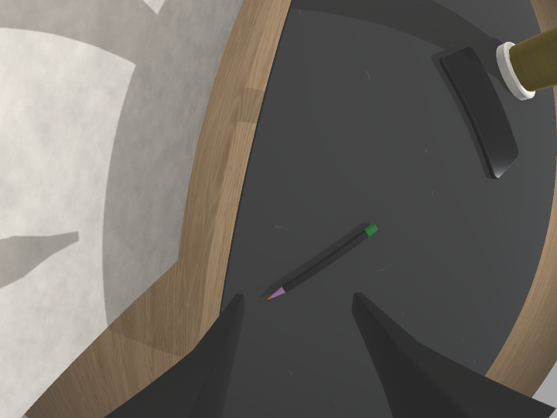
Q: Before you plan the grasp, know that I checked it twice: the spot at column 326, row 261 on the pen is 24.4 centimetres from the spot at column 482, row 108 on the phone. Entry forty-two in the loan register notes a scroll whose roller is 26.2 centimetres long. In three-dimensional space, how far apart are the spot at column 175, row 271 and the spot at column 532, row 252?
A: 97.8 centimetres
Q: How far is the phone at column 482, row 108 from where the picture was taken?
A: 18.2 centimetres
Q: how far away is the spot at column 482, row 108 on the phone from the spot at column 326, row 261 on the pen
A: 24.4 centimetres
